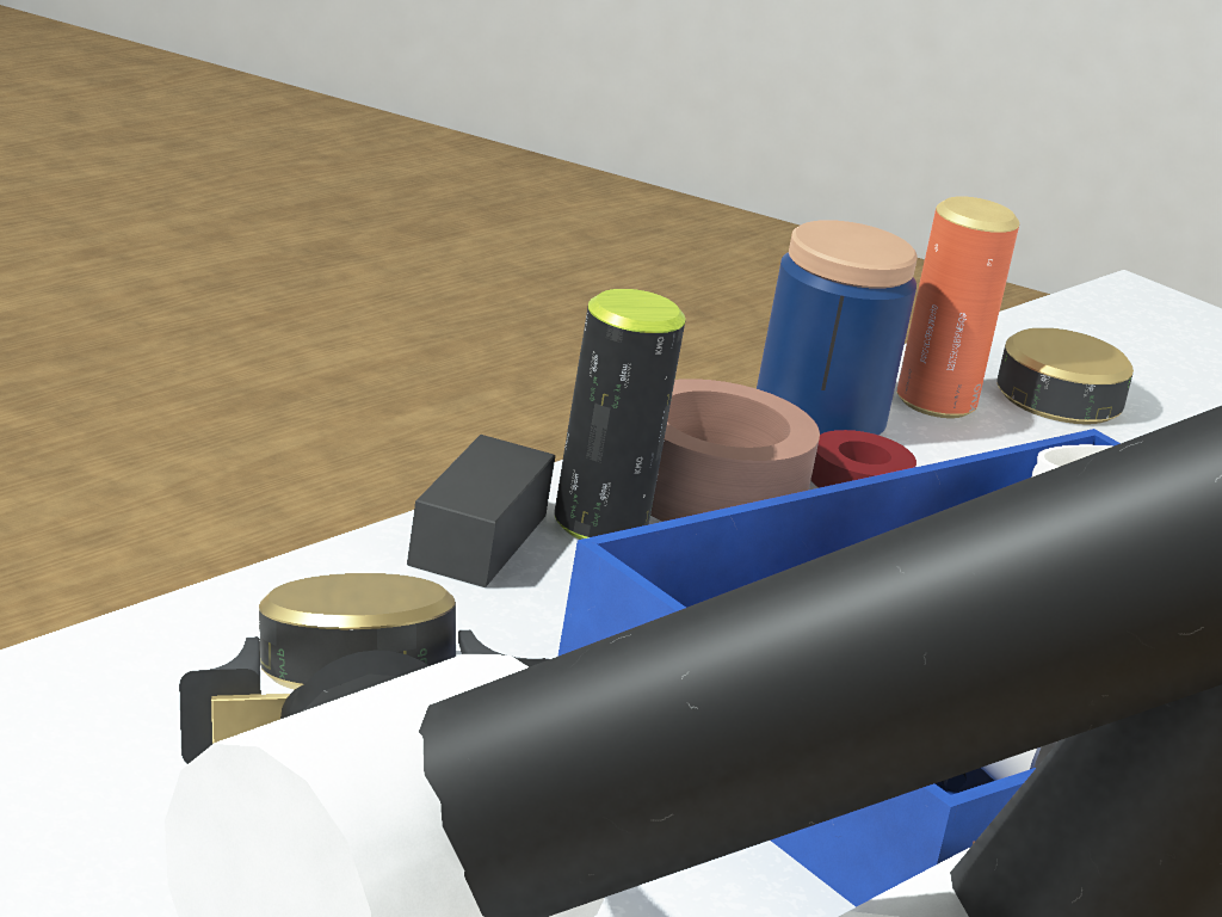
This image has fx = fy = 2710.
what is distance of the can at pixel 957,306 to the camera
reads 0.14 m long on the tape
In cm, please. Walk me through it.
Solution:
Actual size = 14.0 cm (given)
Endpoints: (932, 414), (981, 198)
Apparent size = √((981 - 932)² + (414 - 198)²) = 221 px
Distance = focal length · actual size / apparent size = 2710 · 14.0 / 221 = 171.7 cm
